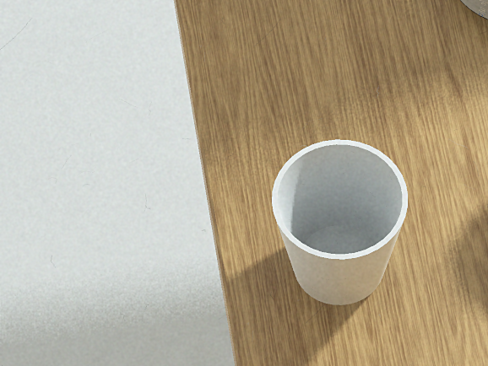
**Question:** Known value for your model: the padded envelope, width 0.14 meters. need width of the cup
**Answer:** 0.07 meters

